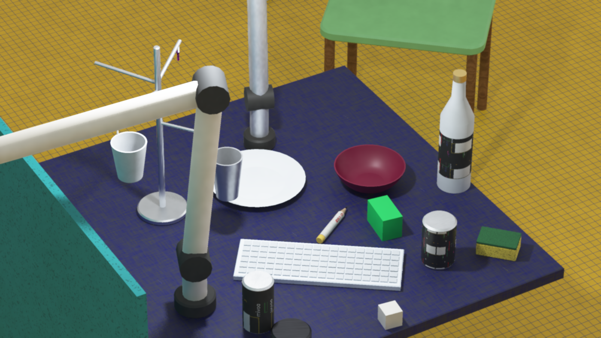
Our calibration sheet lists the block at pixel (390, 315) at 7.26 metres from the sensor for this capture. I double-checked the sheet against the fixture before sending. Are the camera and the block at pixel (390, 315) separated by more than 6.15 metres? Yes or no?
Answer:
yes
